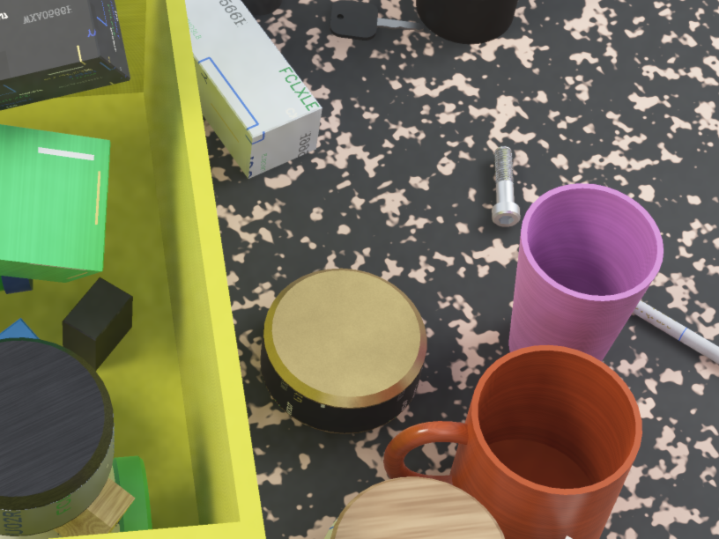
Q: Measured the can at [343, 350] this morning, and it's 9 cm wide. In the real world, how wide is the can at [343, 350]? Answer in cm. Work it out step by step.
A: Actual size ≈ 9.0 cm (as stated)
No estimate is needed, so the answer is 9.0 cm.
